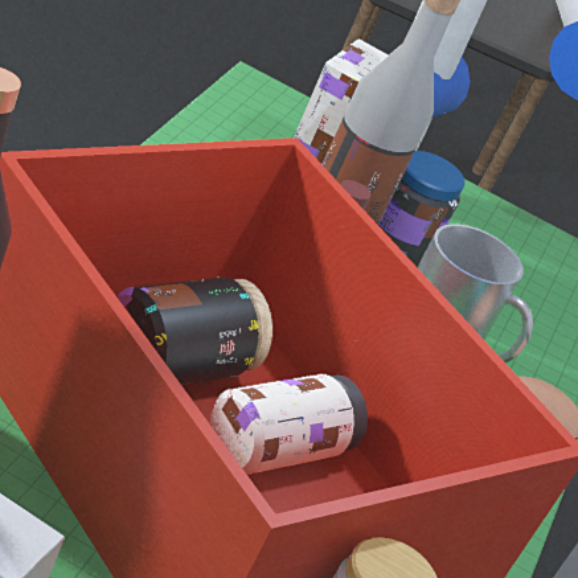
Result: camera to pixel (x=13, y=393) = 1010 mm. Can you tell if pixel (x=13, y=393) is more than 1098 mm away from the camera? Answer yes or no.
no
